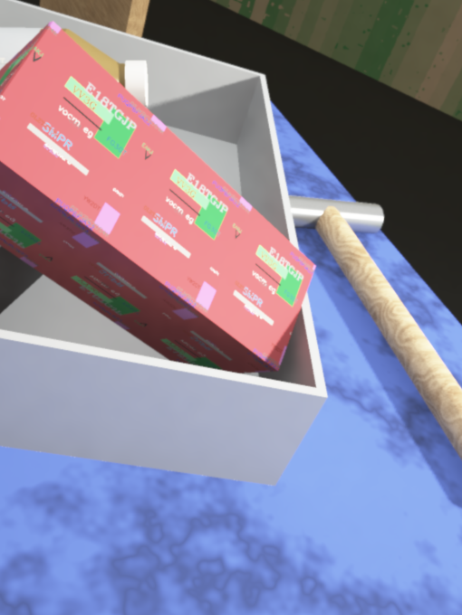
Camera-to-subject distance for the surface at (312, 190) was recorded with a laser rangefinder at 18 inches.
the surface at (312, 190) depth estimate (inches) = 18
